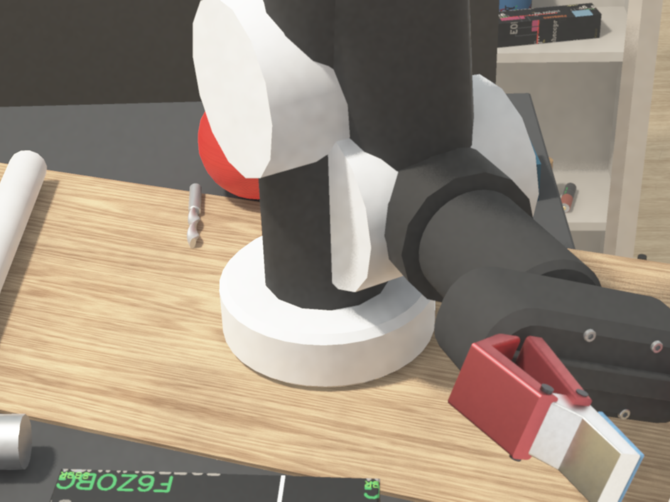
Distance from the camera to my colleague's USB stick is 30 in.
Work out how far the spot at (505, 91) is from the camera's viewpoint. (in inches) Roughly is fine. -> I'd estimate 82 in.
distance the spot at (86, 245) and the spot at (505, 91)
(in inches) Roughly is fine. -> About 54 in apart.
